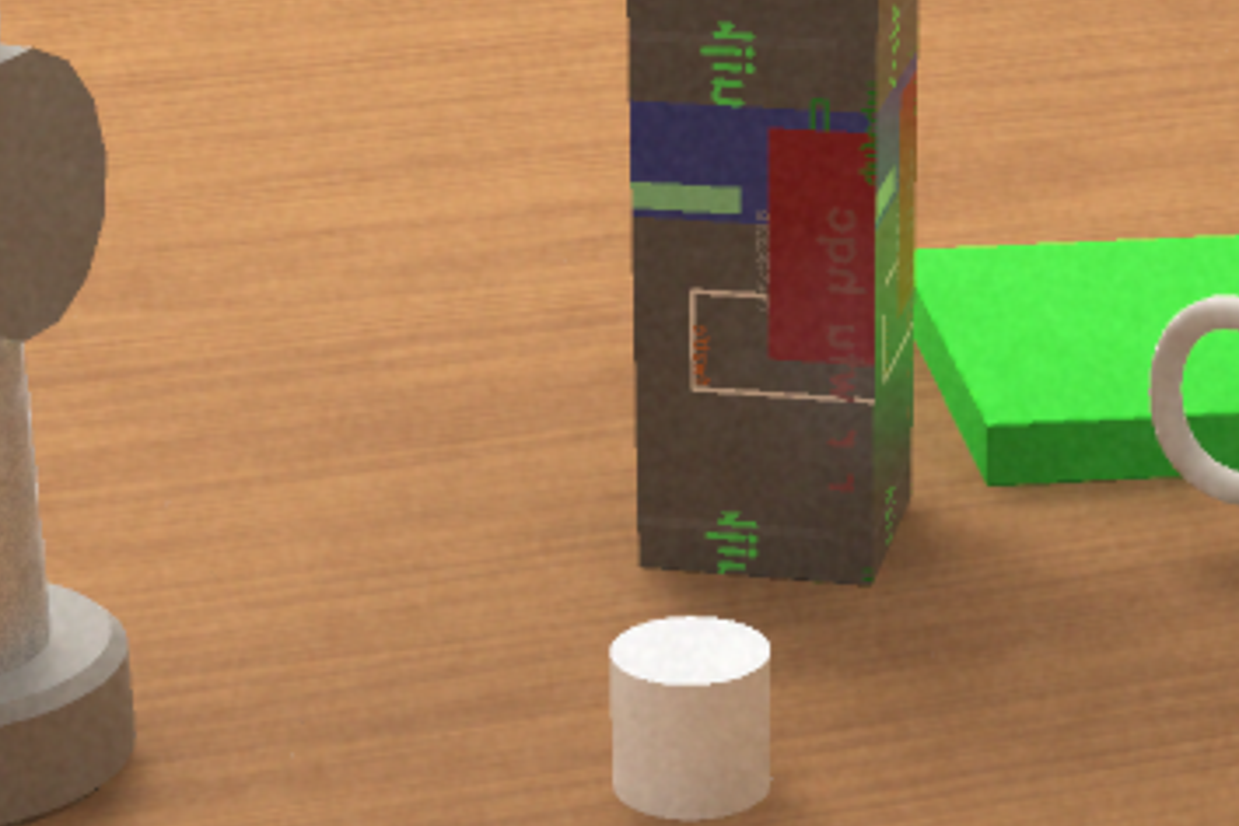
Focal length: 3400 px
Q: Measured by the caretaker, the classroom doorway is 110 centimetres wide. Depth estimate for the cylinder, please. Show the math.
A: Actual span ≈ 3.9 cm
Edge pixels: (614, 717), (768, 717)
Span in the image = 768 - 614 = 154 px
Depth = focal length · actual span / span in the image = 3400 · 3.9 / 154 = 86.1 cm
